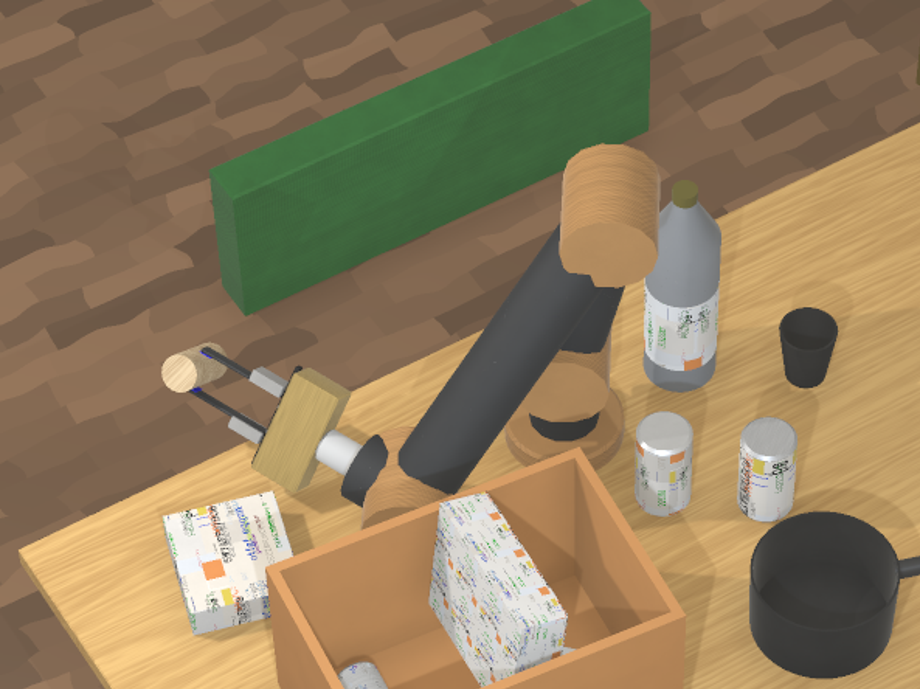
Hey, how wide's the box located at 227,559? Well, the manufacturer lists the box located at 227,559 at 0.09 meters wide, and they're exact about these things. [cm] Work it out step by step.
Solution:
Actual size ≈ 9.0 cm, as given
So the width is 9.0 cm.
